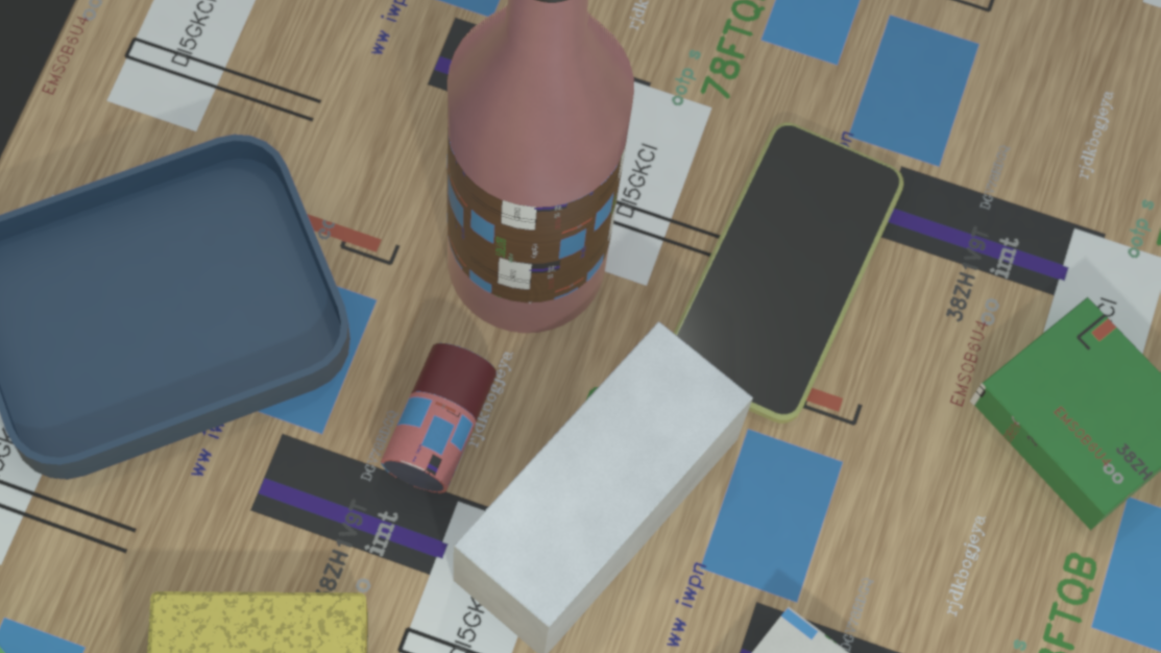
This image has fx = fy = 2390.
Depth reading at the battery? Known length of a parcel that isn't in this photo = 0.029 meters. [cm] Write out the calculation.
True size ≈ 6.7 cm
Endpoints: (410, 484), (468, 350)
Size in the image = √((468 − 410)² + (484 − 350)²) = 146 px
Distance from the camera = focal length × true size ÷ size in the image = 2390 × 6.7 ÷ 146 = 109.7 cm
